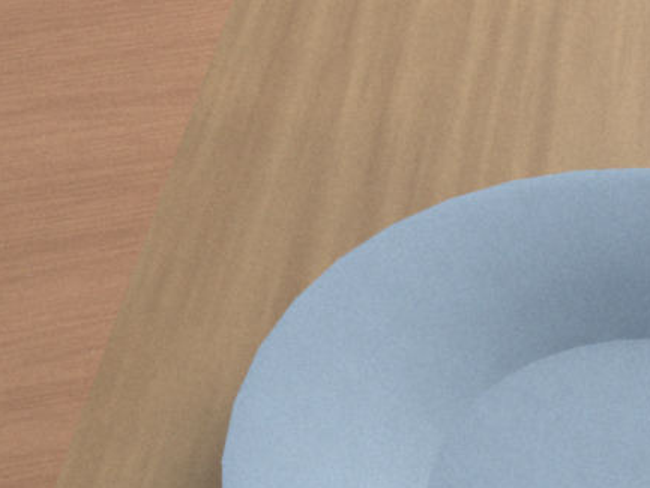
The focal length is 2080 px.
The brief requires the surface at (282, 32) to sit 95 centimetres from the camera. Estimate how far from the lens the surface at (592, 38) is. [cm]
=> approximately 43.2 cm
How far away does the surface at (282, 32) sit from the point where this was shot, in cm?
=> approximately 43.4 cm
